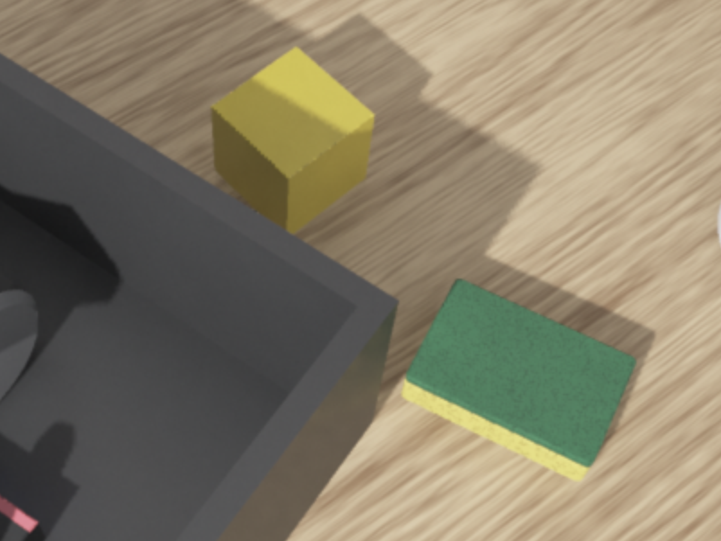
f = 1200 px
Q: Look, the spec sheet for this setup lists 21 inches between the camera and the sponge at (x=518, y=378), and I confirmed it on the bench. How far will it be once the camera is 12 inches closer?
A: 9 inches.
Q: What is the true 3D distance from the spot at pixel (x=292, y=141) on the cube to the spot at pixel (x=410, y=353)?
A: 4.5 inches.
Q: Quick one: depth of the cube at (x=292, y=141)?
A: 21.7 inches.
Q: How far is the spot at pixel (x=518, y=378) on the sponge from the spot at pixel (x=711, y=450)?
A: 3.8 inches.
